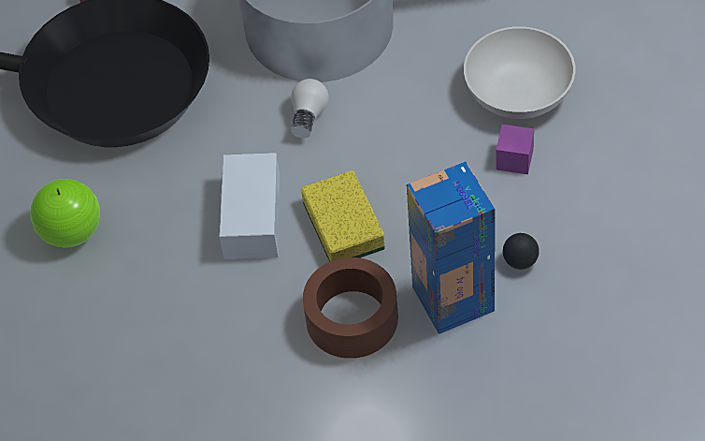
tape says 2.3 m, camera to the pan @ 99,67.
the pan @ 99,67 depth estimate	2.3 m
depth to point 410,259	2.1 m
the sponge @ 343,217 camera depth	2.1 m
